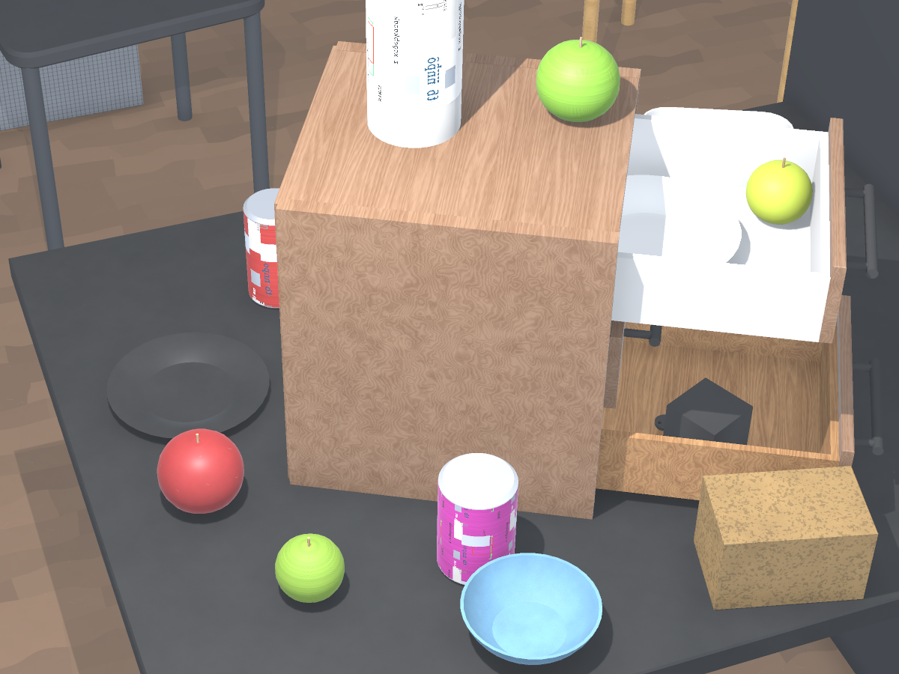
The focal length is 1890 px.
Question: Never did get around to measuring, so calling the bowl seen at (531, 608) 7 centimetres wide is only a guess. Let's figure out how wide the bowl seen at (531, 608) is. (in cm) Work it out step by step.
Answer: Distance from the camera ≈ 171.4 cm
Edges: (461, 608), (601, 608)
Size in pixels = 601 − 461 = 140 px
Actual size = distance from the camera × size in pixels ÷ focal length = 171.4 × 140 ÷ 1890 = 12.7 cm
